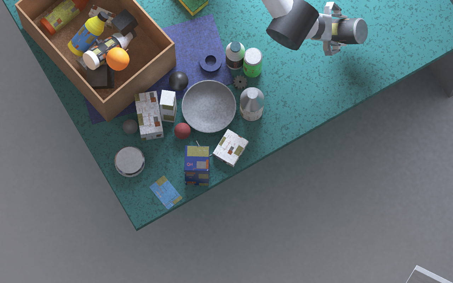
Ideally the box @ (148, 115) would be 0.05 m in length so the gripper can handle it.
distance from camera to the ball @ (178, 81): 5.32 m
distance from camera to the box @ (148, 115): 5.28 m
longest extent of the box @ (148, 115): 0.13 m
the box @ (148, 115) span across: 0.06 m
